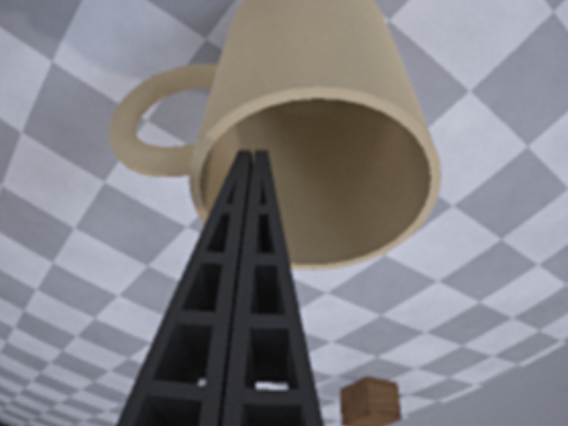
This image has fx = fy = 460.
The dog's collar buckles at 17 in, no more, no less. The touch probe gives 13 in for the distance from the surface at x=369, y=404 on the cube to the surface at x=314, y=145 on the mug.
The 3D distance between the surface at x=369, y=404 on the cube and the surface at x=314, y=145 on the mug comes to 13 in.
